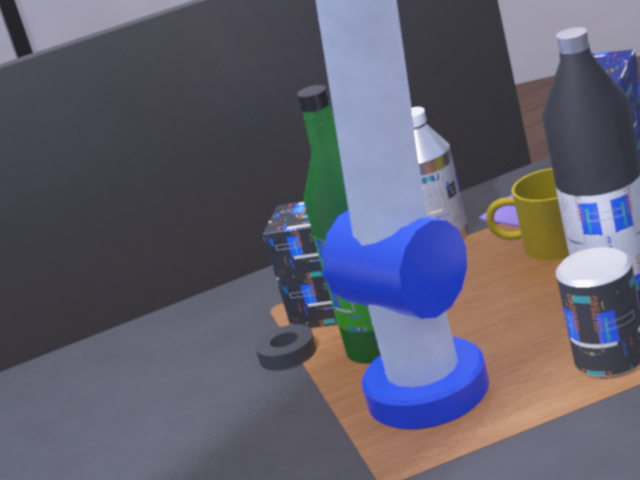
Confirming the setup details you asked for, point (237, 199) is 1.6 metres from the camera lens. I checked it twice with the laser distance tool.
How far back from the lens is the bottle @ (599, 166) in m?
1.11 metres
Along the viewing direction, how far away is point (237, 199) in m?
1.6 metres
